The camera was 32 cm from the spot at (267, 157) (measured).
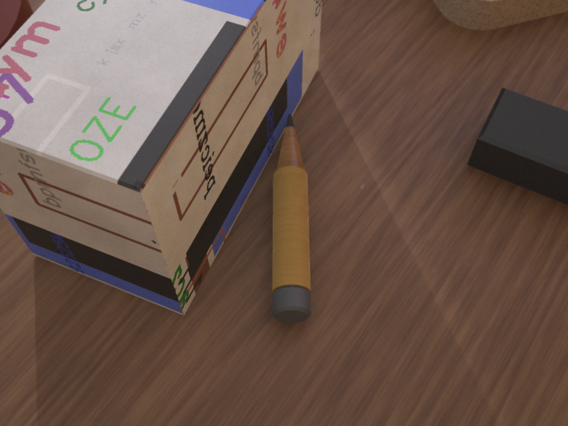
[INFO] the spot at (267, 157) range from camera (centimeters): 32
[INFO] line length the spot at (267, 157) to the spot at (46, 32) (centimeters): 12.2
